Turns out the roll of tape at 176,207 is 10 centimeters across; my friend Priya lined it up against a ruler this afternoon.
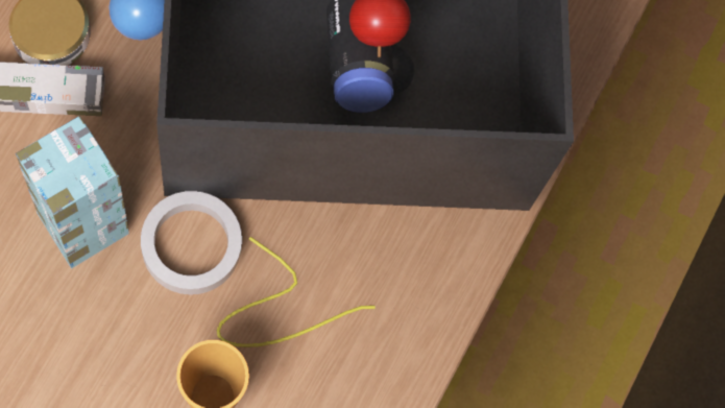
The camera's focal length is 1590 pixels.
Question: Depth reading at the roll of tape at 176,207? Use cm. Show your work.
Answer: Actual size ≈ 10.0 cm (from the question)
Opposite edges: (141, 242), (241, 242)
Size in the image = 241 - 141 = 100 px
Depth = focal length * actual size / size in the image = 1590 * 10.0 / 100 = 159.0 cm
